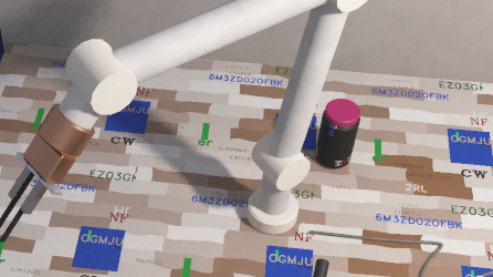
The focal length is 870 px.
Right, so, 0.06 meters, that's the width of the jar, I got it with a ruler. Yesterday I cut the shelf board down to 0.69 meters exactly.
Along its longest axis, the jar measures 0.12 meters.
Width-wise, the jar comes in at 0.06 meters.
